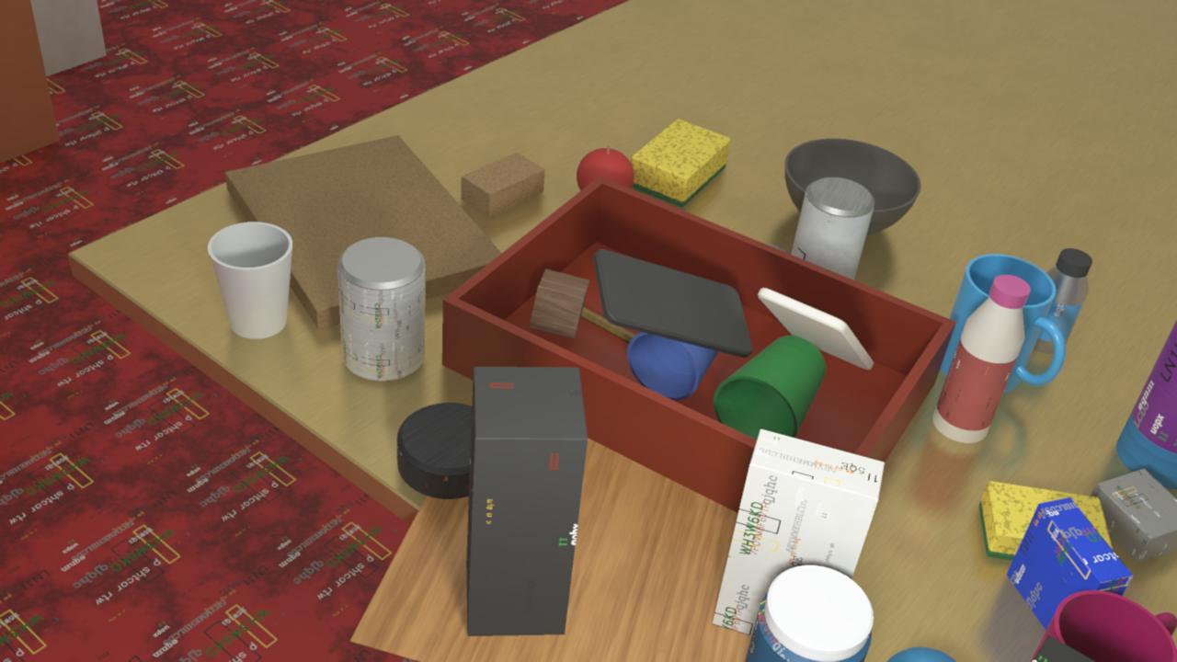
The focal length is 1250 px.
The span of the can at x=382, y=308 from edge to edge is 7.2 cm.
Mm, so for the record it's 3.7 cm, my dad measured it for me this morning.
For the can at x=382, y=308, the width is 3.7 cm.
